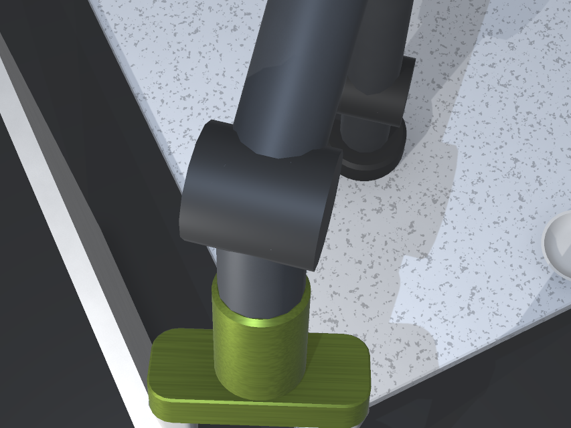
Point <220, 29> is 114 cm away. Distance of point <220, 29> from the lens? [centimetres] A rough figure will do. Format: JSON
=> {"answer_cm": 114}
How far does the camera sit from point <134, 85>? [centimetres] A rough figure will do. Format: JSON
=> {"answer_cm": 112}
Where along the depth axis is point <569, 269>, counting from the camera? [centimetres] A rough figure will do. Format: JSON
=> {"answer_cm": 103}
